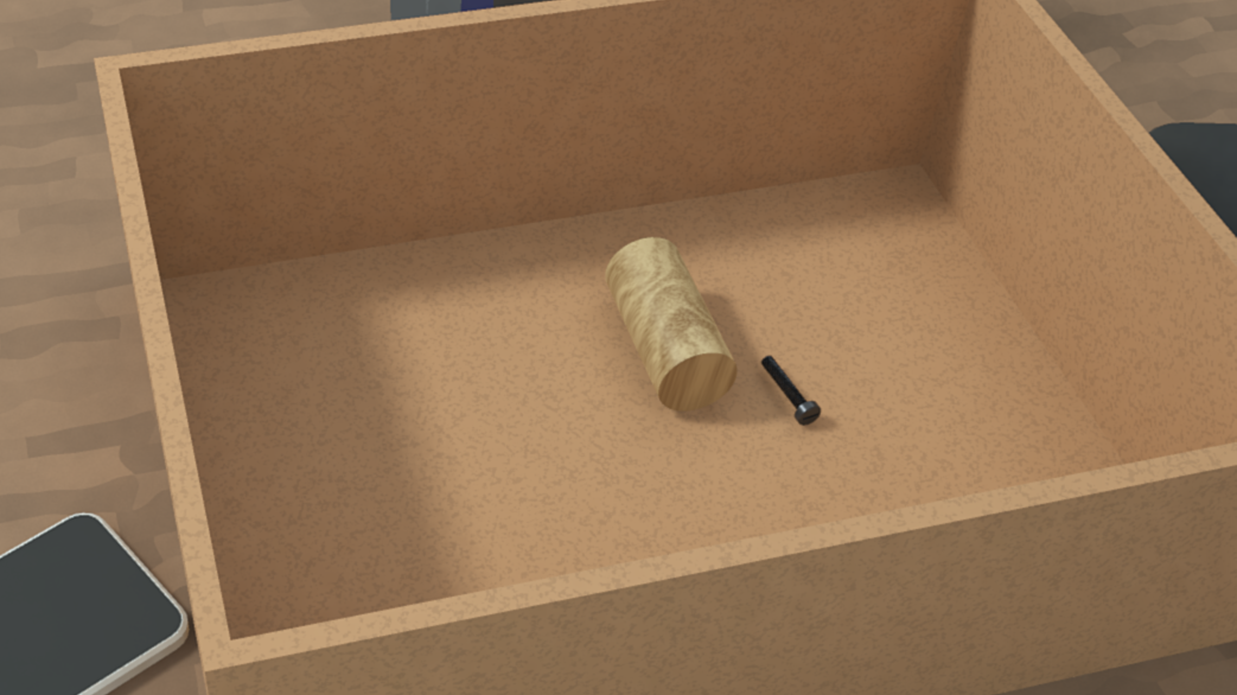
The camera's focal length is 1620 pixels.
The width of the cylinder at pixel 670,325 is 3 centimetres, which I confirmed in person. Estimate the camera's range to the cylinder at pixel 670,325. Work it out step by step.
Physical span ≈ 3.0 cm (given)
Edge pixels: (633, 342), (705, 306)
Apparent span = √((705 - 633)² + (342 - 306)²) = 80 px
Distance from the camera = focal length × physical span / apparent span = 1620 × 3.0 / 80 = 60.8 cm
